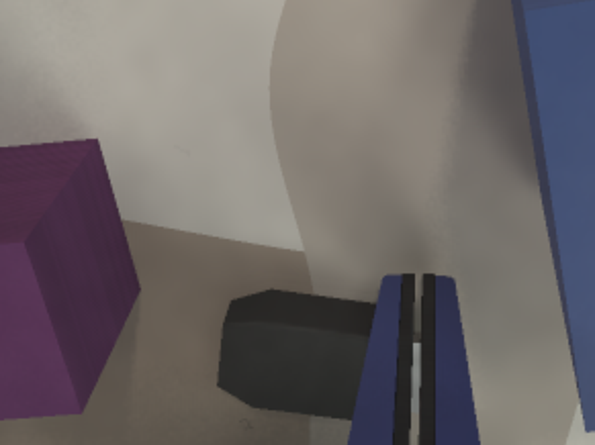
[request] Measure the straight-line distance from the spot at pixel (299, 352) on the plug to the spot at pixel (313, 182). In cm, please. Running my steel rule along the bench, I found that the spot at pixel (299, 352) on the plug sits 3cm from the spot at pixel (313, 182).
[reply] 3cm
